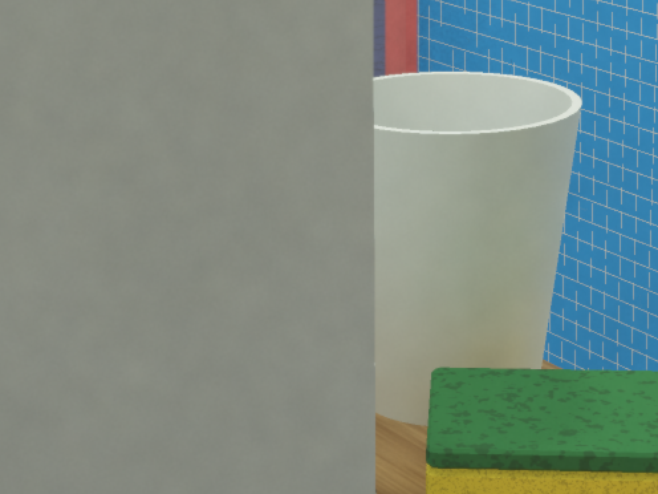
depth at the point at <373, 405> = 527 millimetres
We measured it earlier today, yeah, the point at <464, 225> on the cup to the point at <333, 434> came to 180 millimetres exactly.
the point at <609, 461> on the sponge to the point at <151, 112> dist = 206 millimetres
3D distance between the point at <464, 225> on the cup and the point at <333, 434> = 180 millimetres
